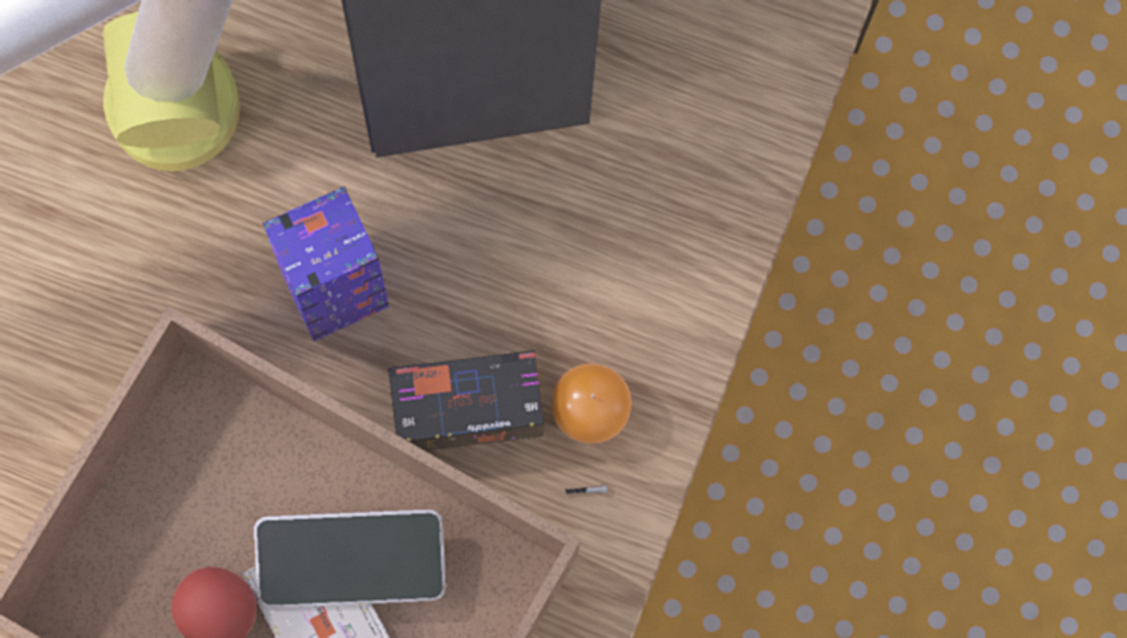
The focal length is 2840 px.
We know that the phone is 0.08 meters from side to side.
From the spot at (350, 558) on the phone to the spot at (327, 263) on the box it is 0.29 meters.
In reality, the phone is 0.08 meters wide.
